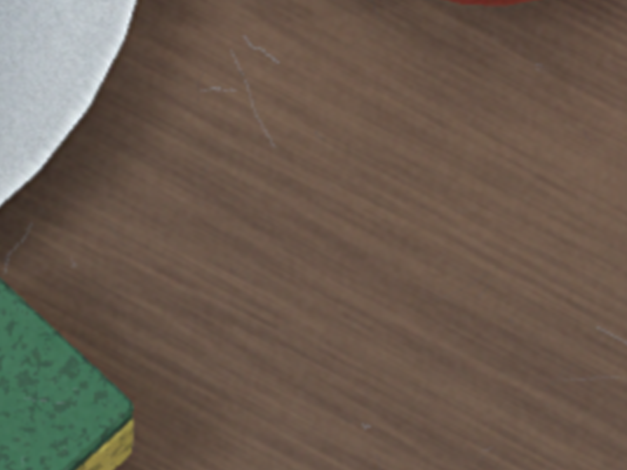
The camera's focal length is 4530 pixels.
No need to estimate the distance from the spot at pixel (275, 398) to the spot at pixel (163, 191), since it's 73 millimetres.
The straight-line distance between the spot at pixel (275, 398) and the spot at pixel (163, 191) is 73 millimetres.
